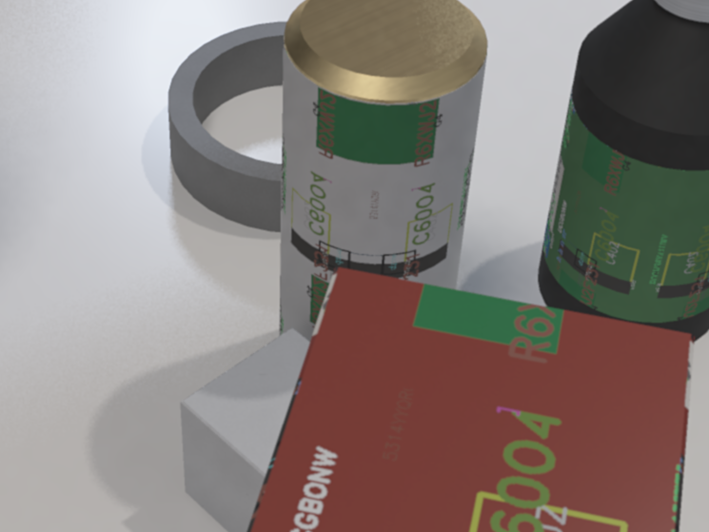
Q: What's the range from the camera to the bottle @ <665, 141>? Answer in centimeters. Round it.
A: 43cm
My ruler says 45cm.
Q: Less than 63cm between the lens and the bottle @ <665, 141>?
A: yes
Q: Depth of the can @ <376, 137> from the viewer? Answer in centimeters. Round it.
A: 40cm
